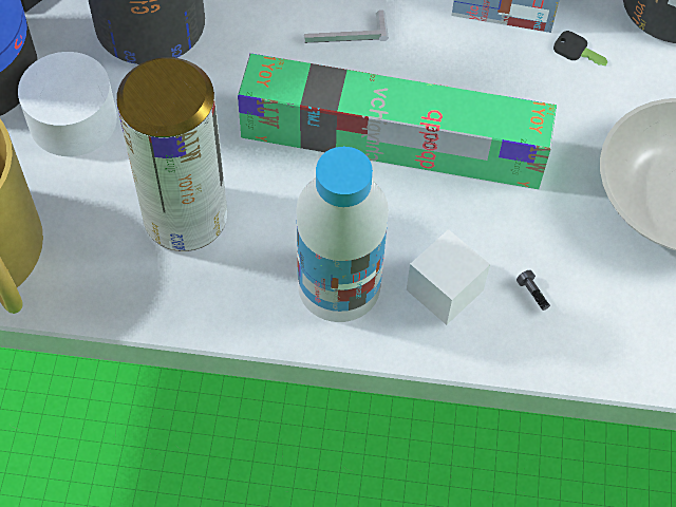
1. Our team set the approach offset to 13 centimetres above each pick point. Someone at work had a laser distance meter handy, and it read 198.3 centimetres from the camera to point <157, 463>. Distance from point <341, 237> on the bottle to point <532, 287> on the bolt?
about 19.2 centimetres
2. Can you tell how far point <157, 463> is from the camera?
198.3 centimetres
